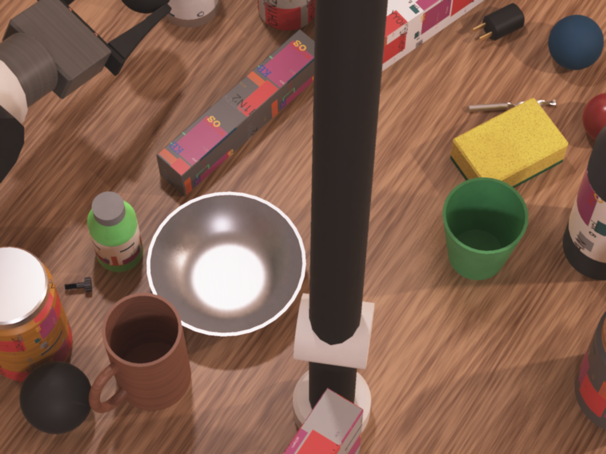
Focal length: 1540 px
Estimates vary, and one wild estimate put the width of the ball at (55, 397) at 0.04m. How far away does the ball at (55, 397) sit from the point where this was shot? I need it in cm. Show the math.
Actual size ≈ 6.2 cm
Opposite edges: (19, 396), (88, 398)
Size in the image = sqrt((88 - 19)^2 + (398 - 396)^2) = 69 px
Depth = focal length * actual size / size in the image = 1540 * 6.2 / 69 = 138.4 cm
